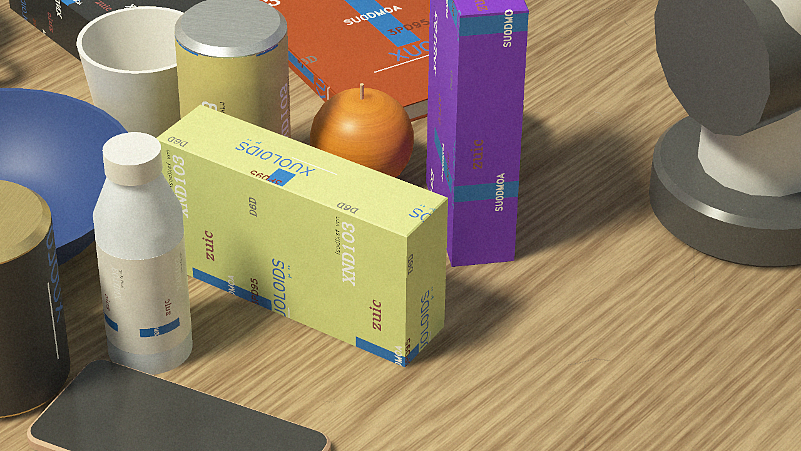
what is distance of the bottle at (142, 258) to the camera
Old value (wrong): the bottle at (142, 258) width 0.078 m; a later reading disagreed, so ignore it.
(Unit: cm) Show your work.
Real size ≈ 4.6 cm
Edge pixels: (98, 258), (185, 248)
Apparent size = √((185 - 98)² + (258 - 248)²) = 88 px
Focal length ≈ 1870 px
Depth = focal length × real size / apparent size = 1870 × 4.6 / 88 = 97.8 cm
